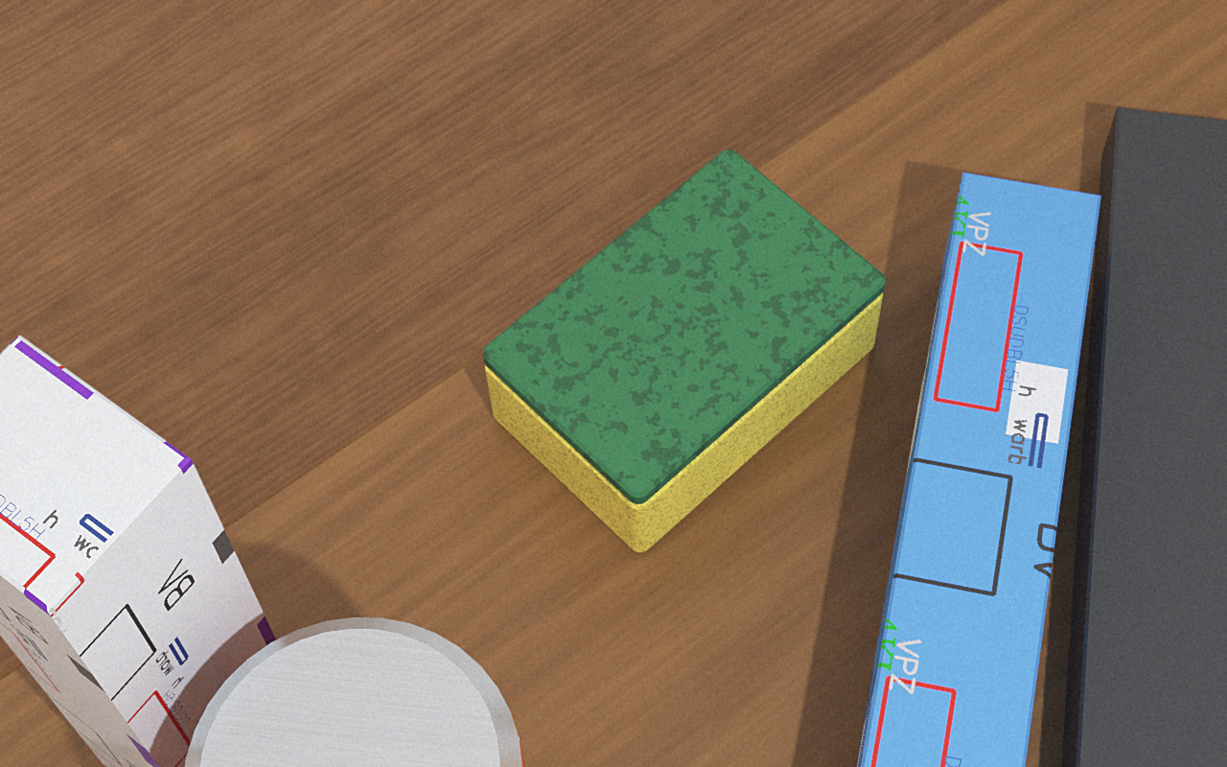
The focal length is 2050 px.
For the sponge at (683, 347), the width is 6.8 centimeters.
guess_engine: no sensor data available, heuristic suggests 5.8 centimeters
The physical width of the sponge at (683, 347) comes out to 6.8 centimeters.
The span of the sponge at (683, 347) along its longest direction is 9.8 centimeters.
